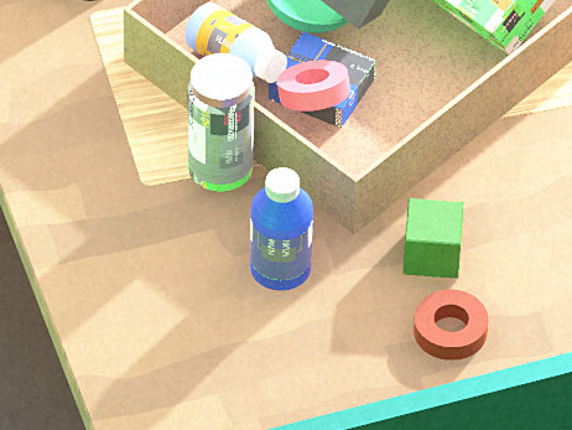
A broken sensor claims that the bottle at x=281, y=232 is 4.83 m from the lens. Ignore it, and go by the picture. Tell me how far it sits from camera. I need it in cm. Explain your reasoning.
Real size ≈ 5.5 cm
Opposite edges: (250, 229), (311, 229)
Apparent size = 311 - 250 = 61 px
Focal length ≈ 4800 px
Depth = focal length * real size / apparent size = 4800 * 5.5 / 61 = 432.8 cm
